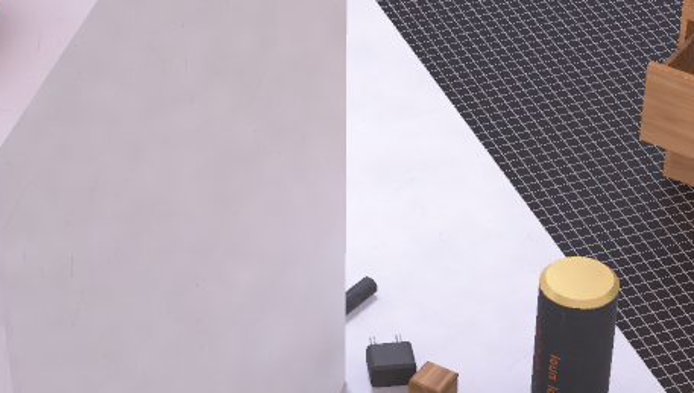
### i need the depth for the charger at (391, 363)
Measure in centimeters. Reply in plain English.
149.4 cm.

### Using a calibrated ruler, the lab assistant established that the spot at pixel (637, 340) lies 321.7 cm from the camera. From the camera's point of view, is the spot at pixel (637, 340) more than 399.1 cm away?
no

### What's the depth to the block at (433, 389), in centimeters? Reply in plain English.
The camera is 160.3 cm from the block at (433, 389).

